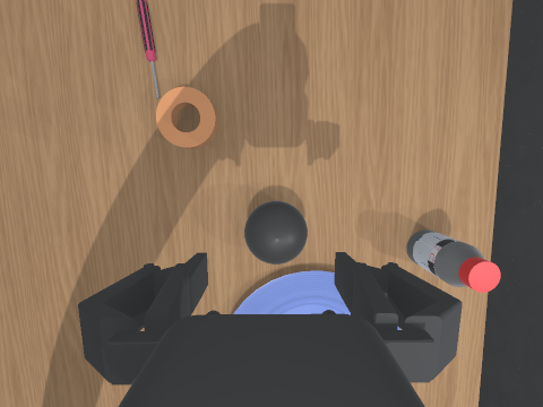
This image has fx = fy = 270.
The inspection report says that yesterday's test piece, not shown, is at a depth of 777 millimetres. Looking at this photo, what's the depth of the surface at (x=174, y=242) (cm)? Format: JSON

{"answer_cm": 33.9}

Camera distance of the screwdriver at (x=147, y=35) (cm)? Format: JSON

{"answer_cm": 29.9}

